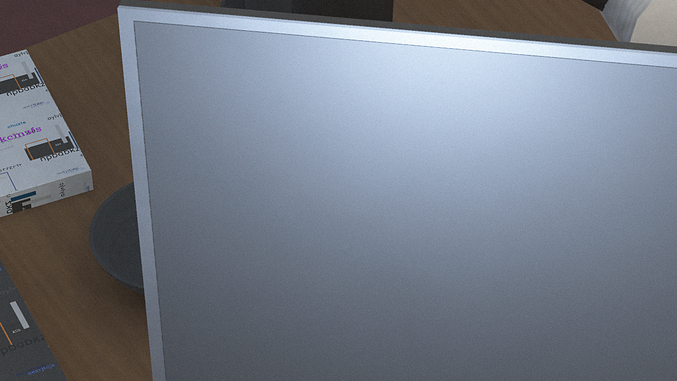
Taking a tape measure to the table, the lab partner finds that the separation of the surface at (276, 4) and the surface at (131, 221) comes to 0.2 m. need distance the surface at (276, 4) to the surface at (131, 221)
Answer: 0.2 m
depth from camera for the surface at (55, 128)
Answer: ~1.66 m
